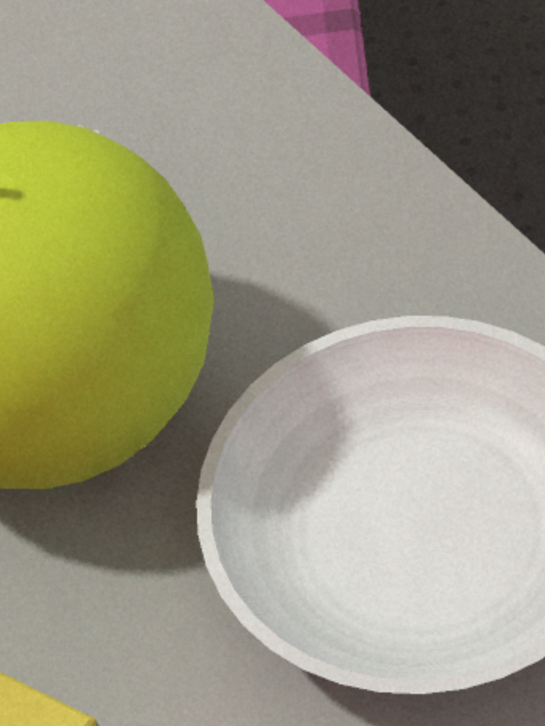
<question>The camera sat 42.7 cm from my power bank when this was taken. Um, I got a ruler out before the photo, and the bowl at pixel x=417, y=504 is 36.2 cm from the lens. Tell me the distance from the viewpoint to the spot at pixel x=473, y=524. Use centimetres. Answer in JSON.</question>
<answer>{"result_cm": 35.8}</answer>
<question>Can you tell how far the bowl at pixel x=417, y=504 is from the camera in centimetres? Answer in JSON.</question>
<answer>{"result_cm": 36.2}</answer>
